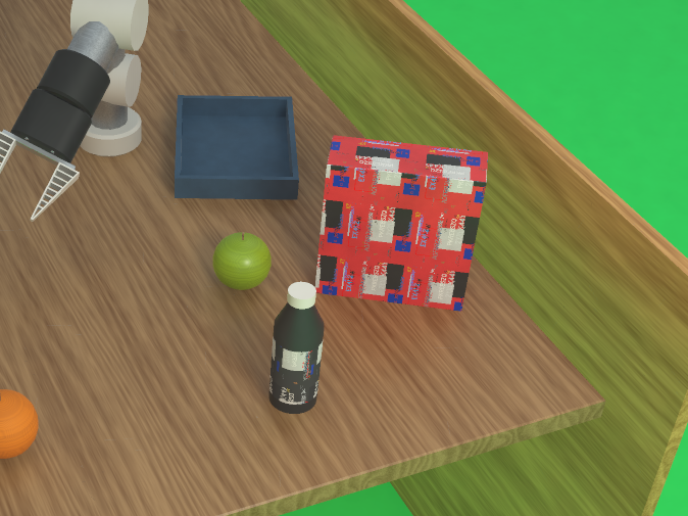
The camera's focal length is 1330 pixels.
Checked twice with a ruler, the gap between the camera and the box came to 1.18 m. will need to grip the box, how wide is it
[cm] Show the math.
Distance from the camera = 118.0 cm (given)
Opposite edges: (322, 212), (475, 231)
Size in the image = sqrt((475 - 322)^2 + (231 - 212)^2) = 154 px
True size = distance from the camera * size in the image / focal length = 118.0 * 154 / 1330 = 13.7 cm
